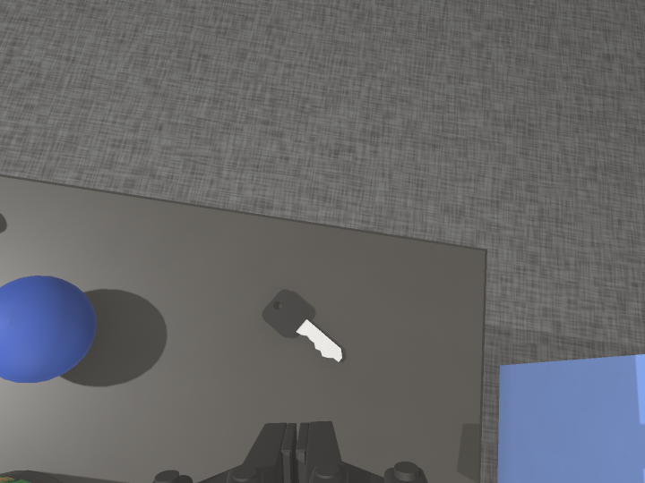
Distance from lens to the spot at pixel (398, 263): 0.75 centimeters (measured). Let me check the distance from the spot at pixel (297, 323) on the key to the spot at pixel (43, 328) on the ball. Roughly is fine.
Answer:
10 centimeters.
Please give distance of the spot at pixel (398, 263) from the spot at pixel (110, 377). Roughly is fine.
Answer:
14 centimeters.
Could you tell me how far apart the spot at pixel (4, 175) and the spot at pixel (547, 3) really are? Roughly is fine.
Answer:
136 centimeters.
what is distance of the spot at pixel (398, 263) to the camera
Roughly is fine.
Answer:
Roughly 23 centimeters. The 0.75 centimeters figure must have the wrong number or unit.
